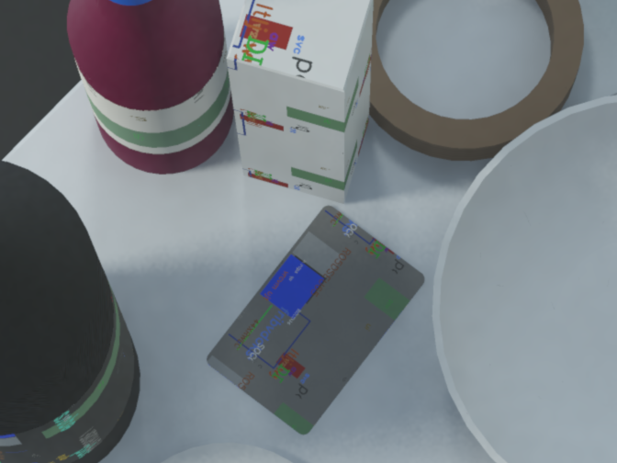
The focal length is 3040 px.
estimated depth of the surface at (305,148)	1.214m
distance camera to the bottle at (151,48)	1.14m
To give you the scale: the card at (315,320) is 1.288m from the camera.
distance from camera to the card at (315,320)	1.288m
